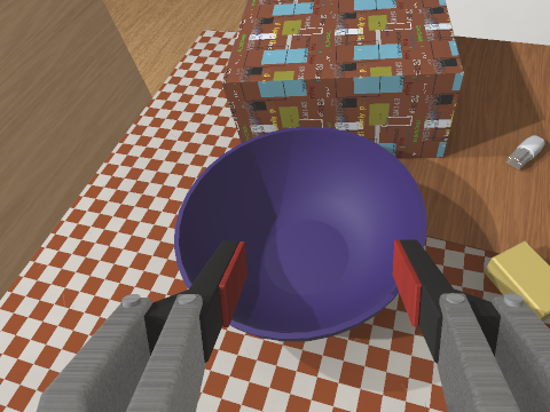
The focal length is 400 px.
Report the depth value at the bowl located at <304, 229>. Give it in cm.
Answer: 30.2 centimeters.
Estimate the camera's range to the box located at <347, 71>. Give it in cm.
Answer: 27.7 centimeters.
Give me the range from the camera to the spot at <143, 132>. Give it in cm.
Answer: 40.9 centimeters.
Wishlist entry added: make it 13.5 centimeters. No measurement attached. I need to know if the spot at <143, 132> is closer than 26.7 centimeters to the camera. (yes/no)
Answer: No.
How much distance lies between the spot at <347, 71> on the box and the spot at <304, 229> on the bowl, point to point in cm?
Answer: 11.9 centimeters.
